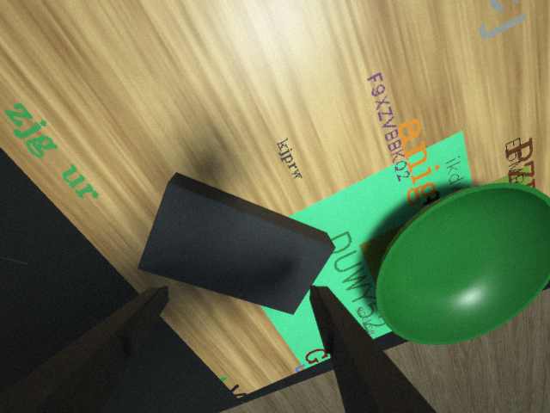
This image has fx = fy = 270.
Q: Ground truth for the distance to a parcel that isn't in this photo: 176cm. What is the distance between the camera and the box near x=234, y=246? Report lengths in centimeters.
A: 15.4cm
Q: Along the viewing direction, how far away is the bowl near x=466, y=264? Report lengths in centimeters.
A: 19.9cm
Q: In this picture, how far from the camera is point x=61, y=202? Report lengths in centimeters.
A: 15.4cm
